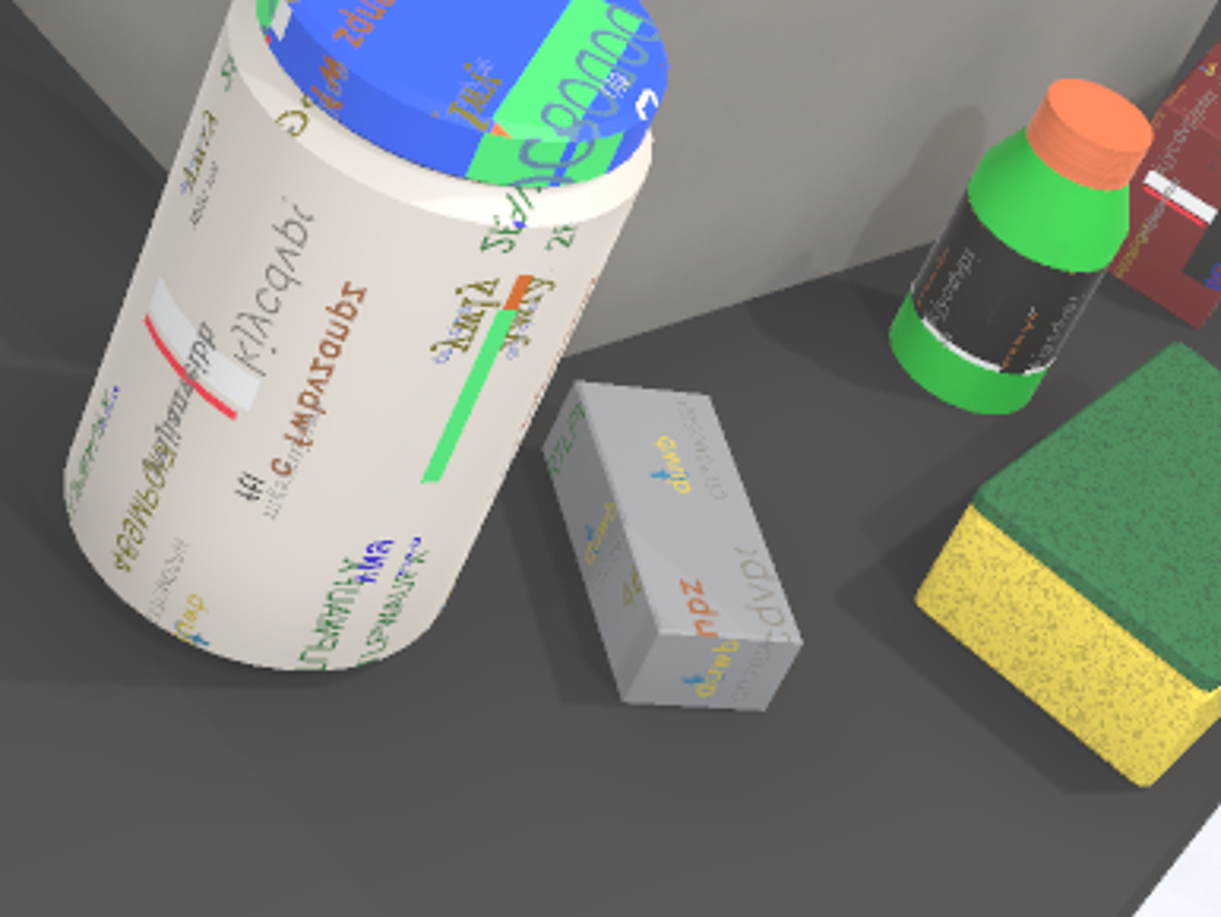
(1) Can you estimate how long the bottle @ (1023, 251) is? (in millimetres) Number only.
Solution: 93
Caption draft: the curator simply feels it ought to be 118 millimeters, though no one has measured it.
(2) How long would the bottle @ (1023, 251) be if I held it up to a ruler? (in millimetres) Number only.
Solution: 93
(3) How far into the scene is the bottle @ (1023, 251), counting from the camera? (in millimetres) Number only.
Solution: 782
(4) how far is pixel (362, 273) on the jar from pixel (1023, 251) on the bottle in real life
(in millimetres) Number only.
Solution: 257
